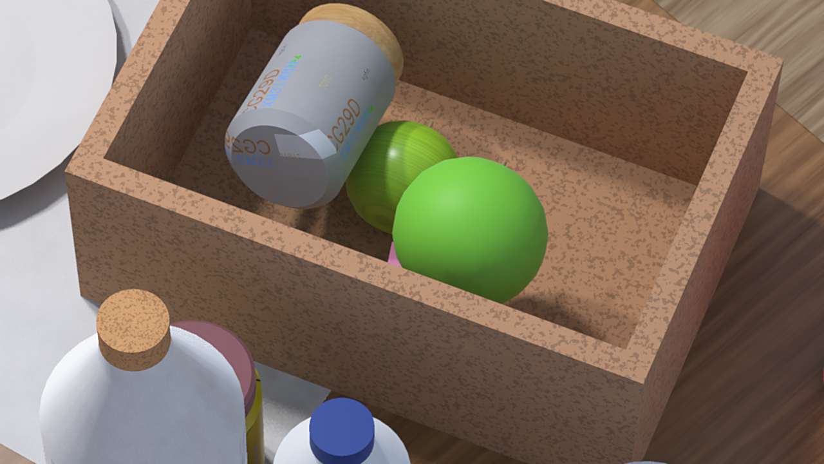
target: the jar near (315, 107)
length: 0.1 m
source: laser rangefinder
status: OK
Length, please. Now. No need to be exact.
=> 0.1 m
